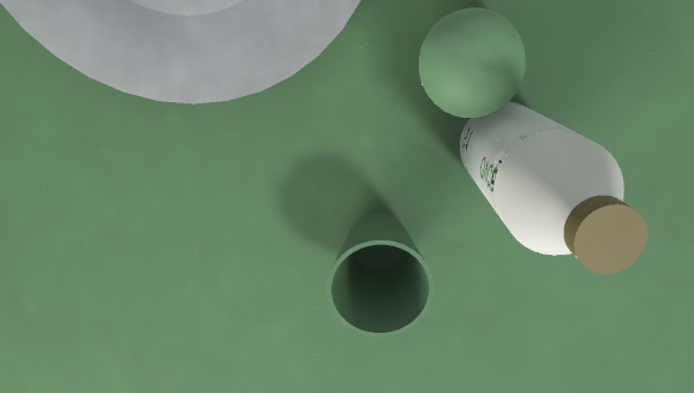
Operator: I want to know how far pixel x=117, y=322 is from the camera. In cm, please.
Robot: 45.3
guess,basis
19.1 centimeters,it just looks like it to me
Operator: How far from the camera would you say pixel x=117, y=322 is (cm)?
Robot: 45.3
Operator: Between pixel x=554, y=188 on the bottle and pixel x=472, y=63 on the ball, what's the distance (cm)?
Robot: 10.8
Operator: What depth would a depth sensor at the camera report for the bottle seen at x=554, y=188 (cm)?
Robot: 24.6
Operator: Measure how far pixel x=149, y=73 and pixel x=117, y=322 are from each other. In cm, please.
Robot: 19.8
